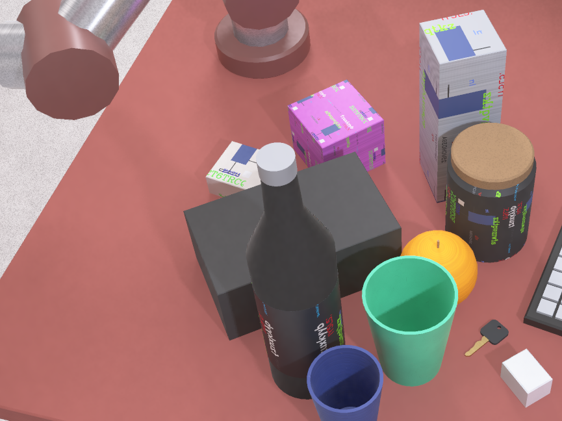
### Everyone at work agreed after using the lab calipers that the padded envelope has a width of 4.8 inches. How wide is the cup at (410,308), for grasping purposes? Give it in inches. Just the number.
3.2

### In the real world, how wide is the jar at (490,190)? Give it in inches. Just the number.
3.3

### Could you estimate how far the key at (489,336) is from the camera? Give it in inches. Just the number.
37.4

